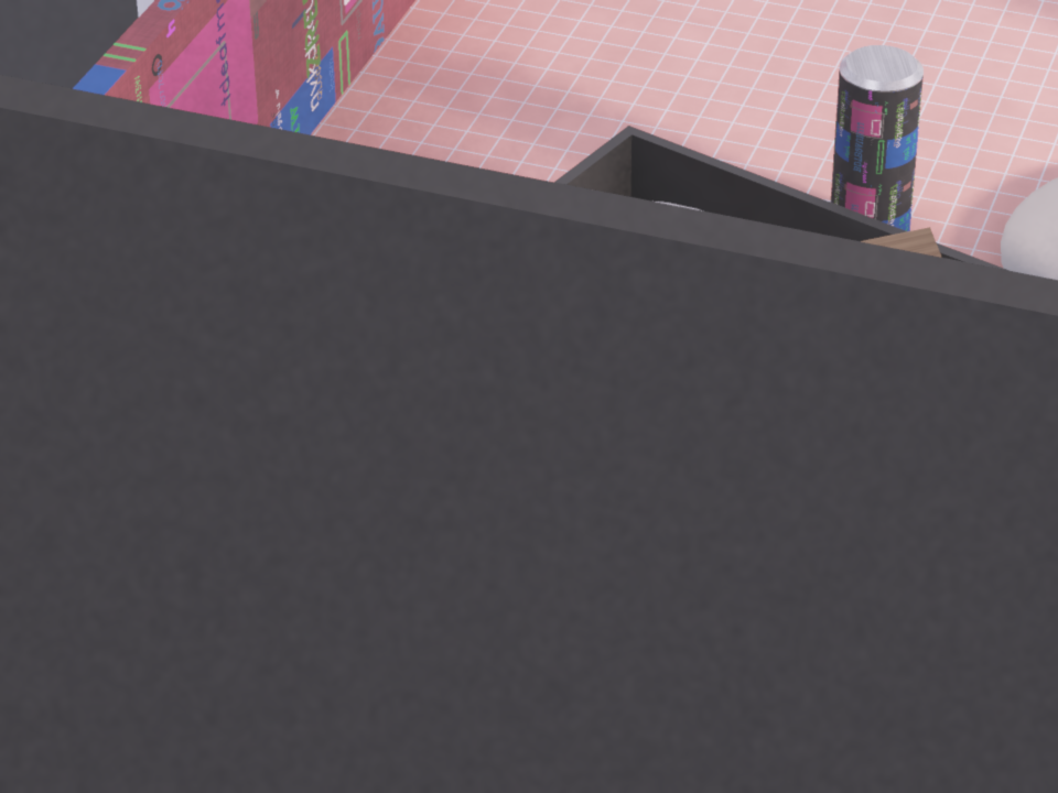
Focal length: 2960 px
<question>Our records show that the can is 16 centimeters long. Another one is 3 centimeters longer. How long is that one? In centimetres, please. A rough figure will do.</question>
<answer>19 centimeters</answer>
